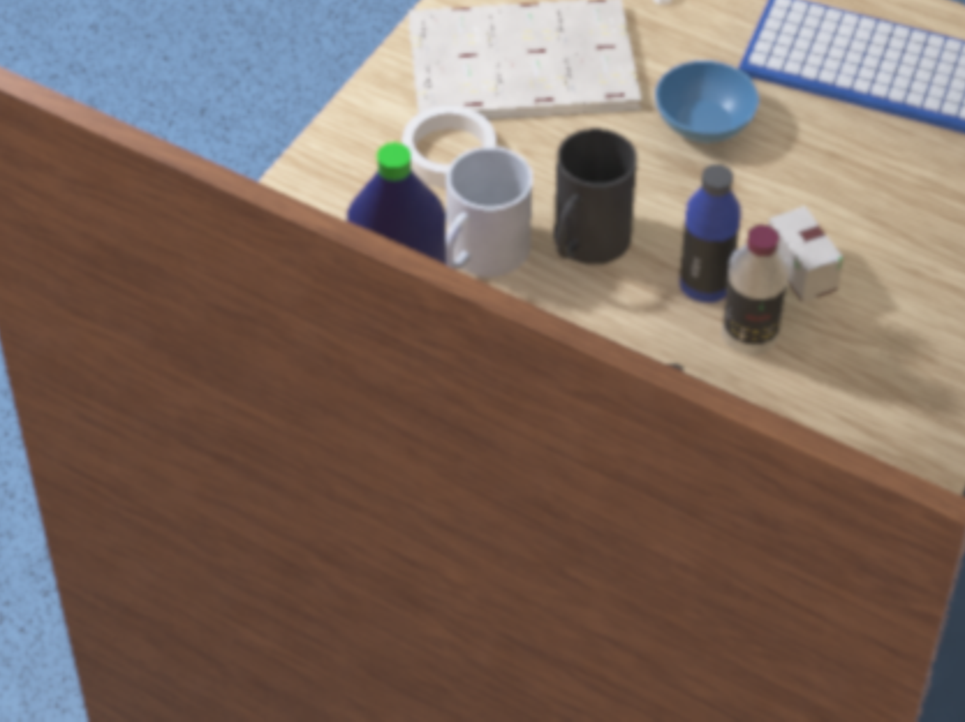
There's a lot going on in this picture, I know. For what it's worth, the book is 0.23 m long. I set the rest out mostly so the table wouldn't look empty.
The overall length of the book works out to 0.23 m.
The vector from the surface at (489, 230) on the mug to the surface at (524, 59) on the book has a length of 0.3 m.
